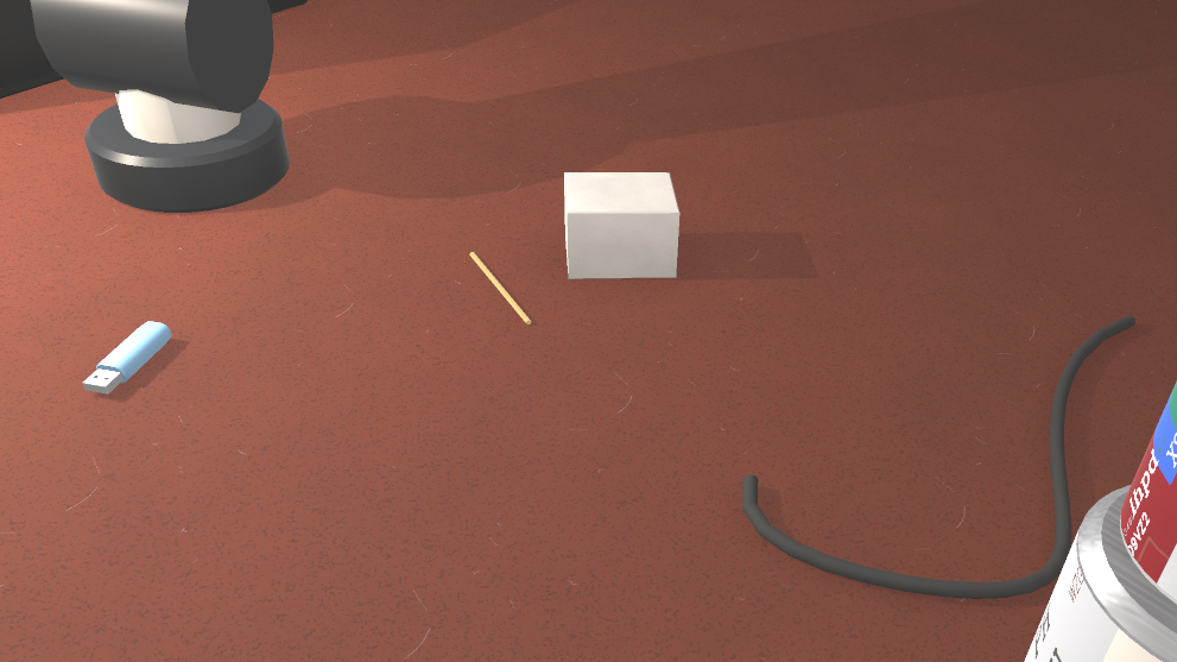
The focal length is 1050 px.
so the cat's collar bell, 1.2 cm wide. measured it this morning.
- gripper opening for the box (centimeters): 6.3
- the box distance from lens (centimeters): 58.9
